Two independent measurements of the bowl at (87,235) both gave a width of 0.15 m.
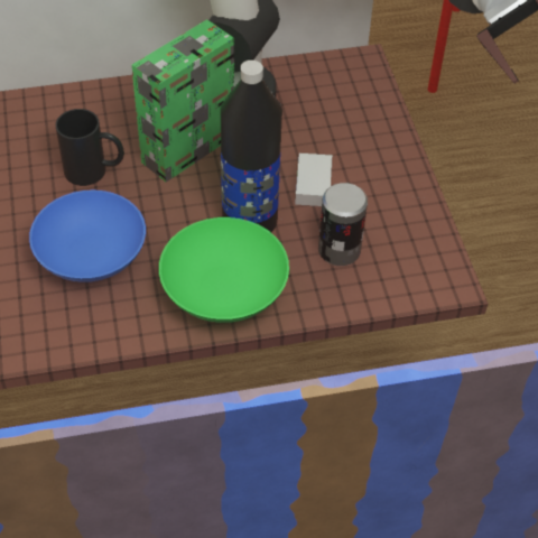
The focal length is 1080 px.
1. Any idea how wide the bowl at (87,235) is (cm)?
15 centimetres.
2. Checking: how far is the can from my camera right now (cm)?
137 centimetres.
